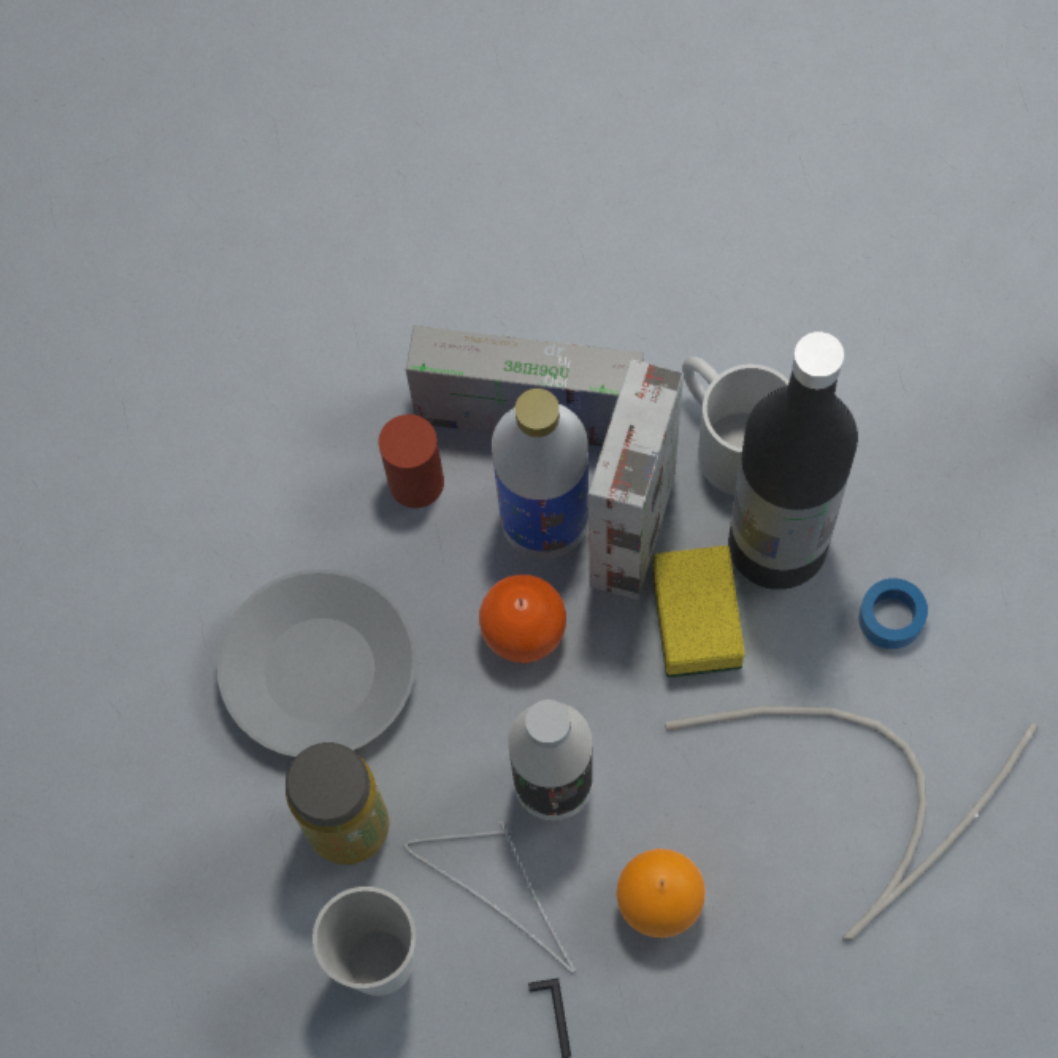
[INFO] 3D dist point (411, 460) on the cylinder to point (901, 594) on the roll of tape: 0.4 m
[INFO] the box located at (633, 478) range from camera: 1.3 m
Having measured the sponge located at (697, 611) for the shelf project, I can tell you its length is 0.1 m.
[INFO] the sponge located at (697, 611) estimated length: 0.1 m
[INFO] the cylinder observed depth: 1.5 m
